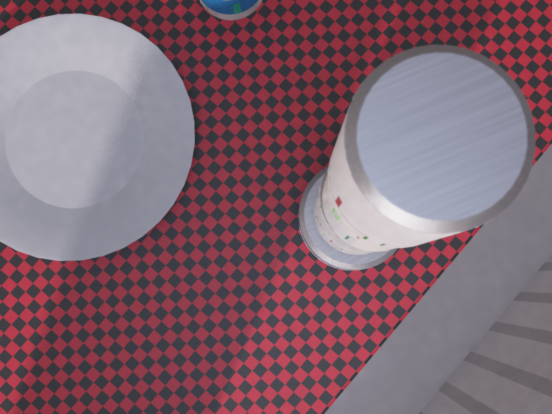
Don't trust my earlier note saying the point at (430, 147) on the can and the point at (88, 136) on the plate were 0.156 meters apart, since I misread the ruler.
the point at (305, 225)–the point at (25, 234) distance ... 0.221 meters
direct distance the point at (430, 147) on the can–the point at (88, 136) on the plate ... 0.454 meters
